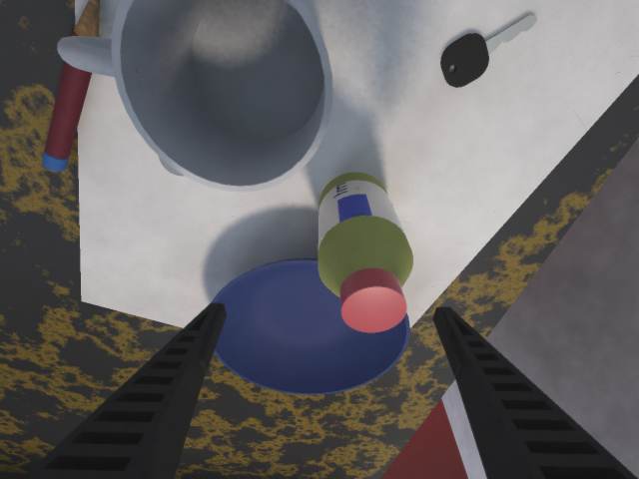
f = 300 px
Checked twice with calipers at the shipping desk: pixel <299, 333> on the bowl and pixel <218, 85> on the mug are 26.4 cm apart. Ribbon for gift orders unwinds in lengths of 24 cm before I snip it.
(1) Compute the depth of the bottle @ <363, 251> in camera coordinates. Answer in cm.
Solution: 16.7 cm
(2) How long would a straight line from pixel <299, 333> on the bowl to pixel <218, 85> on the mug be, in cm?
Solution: 26.4 cm
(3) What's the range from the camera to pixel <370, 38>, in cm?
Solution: 19.4 cm
